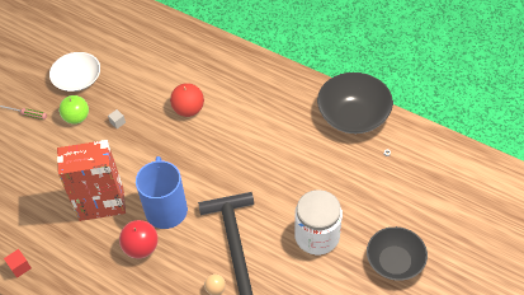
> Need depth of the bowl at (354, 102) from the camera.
5.6 ft
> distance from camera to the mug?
5.1 ft
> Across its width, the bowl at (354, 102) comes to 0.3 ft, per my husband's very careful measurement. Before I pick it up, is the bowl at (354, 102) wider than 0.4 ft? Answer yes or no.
no
